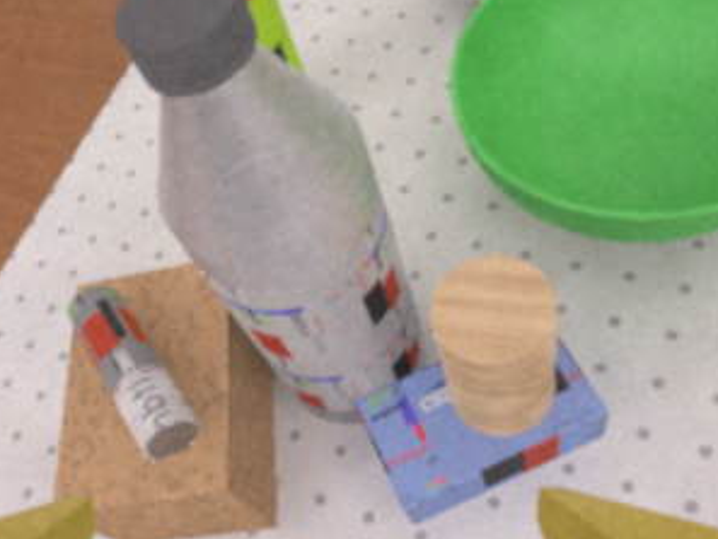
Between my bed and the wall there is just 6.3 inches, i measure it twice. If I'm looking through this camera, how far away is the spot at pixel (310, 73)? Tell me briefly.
Approximately 16.8 inches.
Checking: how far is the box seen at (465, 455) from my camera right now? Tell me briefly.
10.5 inches.
